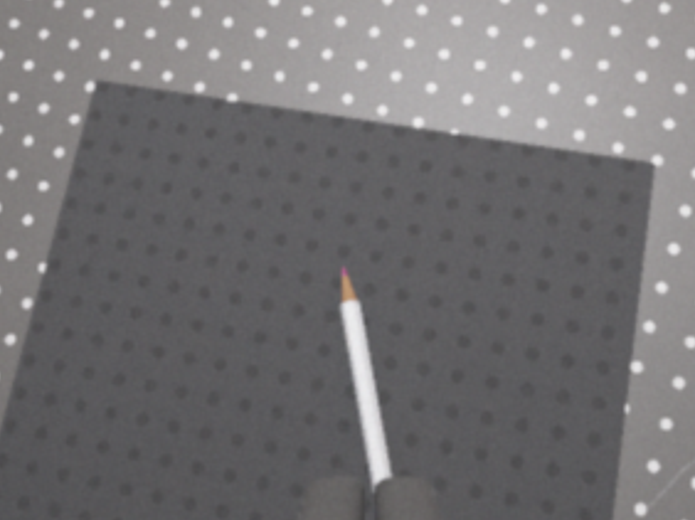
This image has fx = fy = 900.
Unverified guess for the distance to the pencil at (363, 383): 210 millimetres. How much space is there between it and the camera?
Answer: 401 millimetres
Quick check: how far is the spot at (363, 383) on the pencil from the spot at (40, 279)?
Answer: 165 millimetres
